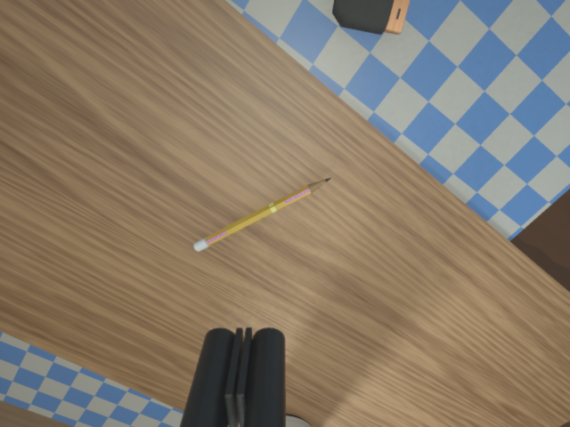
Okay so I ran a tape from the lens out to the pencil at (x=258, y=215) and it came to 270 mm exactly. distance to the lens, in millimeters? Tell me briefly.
The answer is 270 mm.

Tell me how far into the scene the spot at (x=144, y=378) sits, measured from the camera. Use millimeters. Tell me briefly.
It's 366 mm away.

